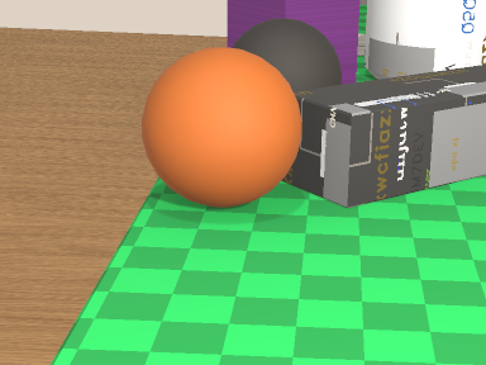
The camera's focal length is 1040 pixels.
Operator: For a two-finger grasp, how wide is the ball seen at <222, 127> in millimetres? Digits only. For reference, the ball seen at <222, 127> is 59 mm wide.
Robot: 59
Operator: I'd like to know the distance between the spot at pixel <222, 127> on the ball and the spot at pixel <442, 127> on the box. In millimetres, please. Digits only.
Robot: 105
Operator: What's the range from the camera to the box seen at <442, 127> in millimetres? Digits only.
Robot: 434
